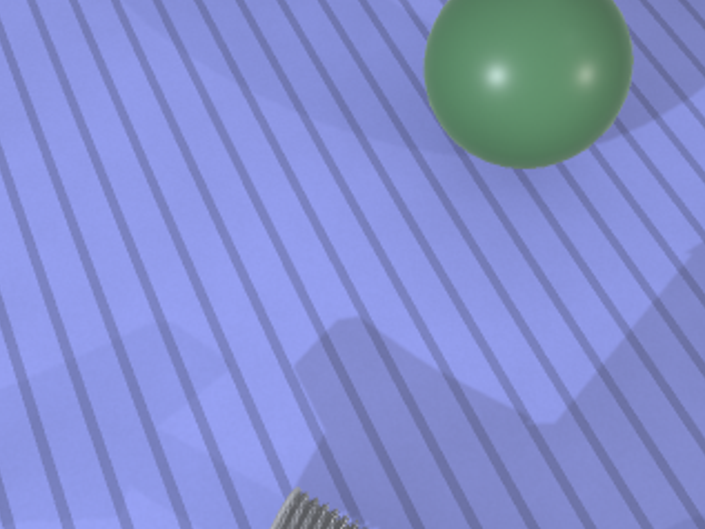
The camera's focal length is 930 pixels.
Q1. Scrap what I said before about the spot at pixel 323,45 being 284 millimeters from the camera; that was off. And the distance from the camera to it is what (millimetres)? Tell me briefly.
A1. I'd estimate 224 millimeters.

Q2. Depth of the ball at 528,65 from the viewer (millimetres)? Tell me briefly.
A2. Approximately 175 millimeters.

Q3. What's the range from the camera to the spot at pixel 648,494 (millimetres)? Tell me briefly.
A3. Around 174 millimeters.

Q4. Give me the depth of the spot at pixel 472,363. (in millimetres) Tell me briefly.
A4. That's 185 millimeters.

